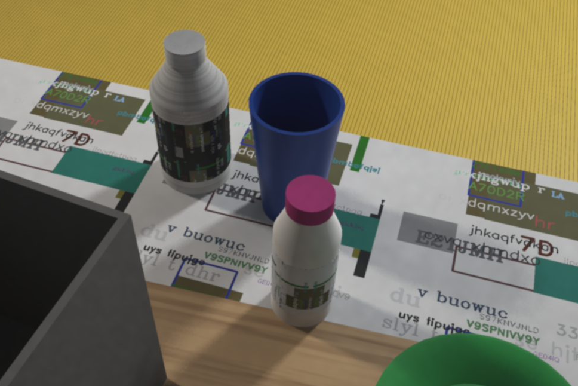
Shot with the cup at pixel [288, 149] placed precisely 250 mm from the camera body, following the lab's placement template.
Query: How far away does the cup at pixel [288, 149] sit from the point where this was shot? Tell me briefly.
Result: From what you told me, 250 mm.
